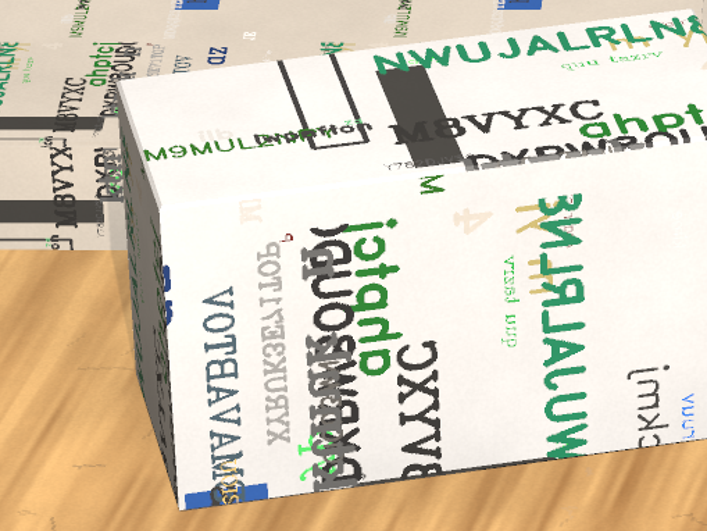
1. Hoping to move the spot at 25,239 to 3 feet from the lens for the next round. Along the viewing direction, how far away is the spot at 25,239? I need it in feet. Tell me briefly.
5 feet, roughly.
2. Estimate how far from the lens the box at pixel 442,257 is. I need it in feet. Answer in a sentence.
It's about 4 feet away.
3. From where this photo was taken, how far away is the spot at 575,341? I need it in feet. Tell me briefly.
Somewhere near 4 feet.
